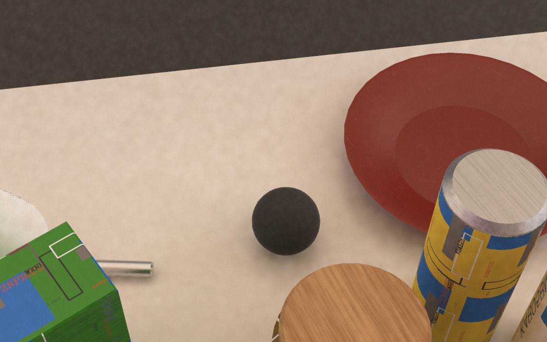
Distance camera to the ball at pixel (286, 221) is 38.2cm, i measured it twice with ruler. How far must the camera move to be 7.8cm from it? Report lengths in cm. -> 30.4cm
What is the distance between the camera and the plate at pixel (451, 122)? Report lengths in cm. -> about 45.5cm
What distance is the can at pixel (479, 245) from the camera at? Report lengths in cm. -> about 30.4cm
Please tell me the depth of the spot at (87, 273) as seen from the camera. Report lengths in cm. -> about 24.2cm
